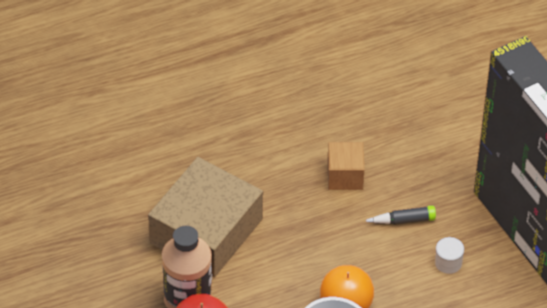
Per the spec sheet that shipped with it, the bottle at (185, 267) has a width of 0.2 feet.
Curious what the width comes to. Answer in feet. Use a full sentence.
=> For the bottle at (185, 267), the width is 0.2 feet.
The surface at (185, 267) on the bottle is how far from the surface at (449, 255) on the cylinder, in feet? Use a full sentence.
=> Measured point to point, the surface at (449, 255) on the cylinder and the surface at (185, 267) on the bottle are 1.2 feet apart.
